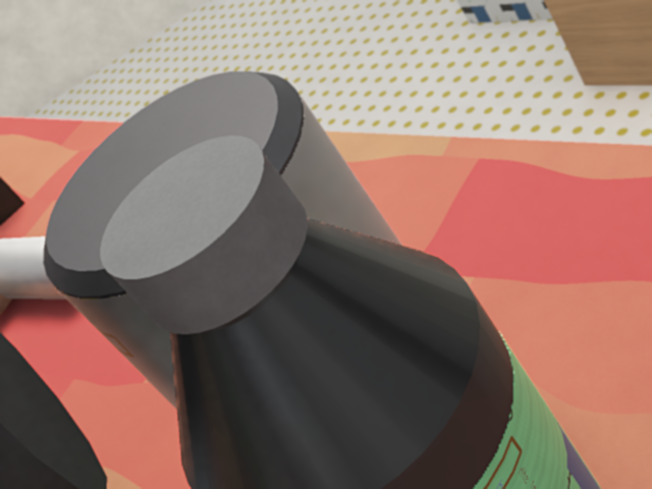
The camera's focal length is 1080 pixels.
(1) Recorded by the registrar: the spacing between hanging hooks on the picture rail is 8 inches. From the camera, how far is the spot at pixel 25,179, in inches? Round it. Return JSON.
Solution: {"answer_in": 23}
